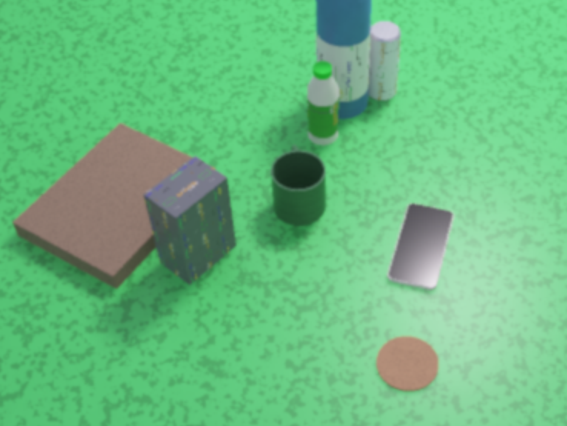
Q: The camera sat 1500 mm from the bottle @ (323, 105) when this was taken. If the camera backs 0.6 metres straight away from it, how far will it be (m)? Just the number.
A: 2.1
